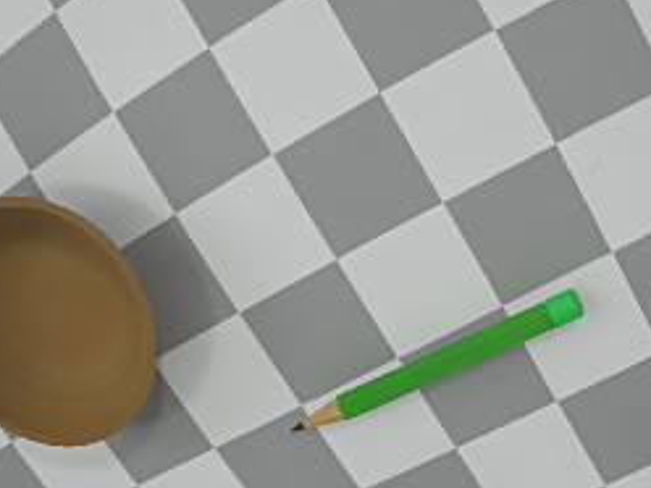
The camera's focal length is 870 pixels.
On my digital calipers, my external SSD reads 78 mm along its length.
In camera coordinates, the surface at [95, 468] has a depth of 297 mm.
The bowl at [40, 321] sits 277 mm from the camera.
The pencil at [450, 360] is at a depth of 250 mm.
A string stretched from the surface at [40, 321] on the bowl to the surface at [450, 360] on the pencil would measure 134 mm.
